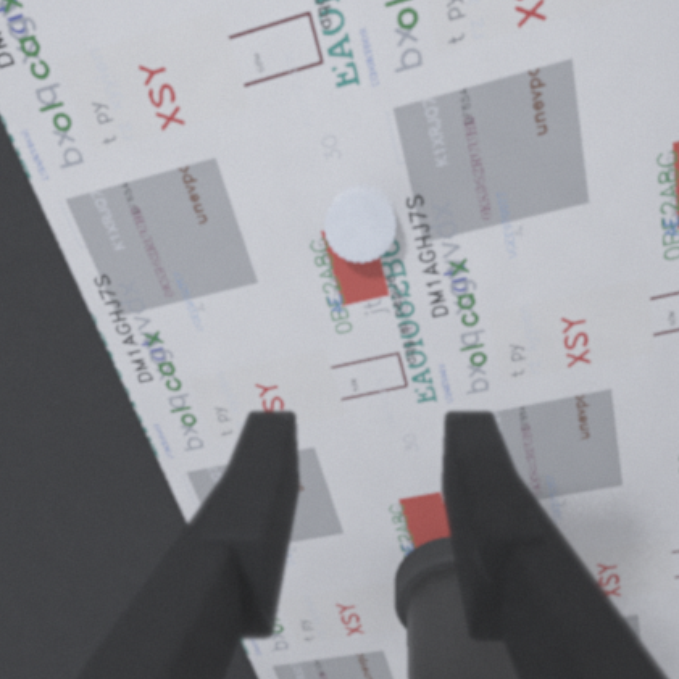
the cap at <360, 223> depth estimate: 30 cm
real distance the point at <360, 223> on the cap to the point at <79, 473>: 115 cm
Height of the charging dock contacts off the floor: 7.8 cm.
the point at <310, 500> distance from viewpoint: 41 cm
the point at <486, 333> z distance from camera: 35 cm
